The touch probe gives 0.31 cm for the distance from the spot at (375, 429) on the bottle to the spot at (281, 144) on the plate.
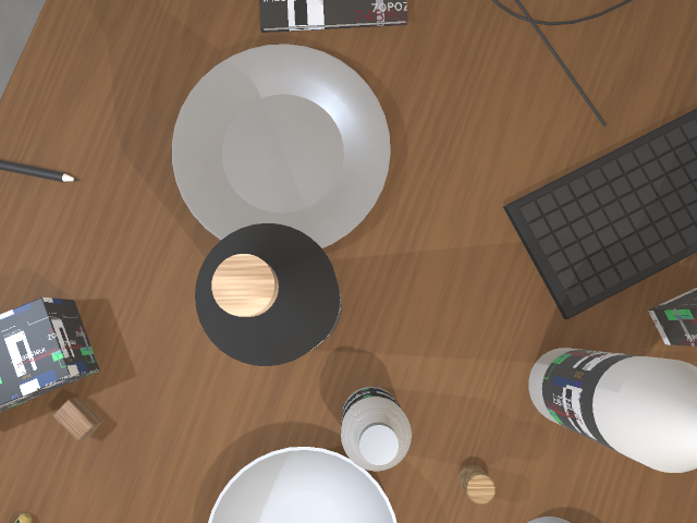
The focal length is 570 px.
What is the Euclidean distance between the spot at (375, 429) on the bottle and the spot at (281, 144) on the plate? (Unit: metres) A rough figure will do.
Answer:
0.31 cm can't be right. It looks like about 0.31 m.
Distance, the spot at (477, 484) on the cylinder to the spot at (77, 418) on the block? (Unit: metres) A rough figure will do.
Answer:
0.38 m.
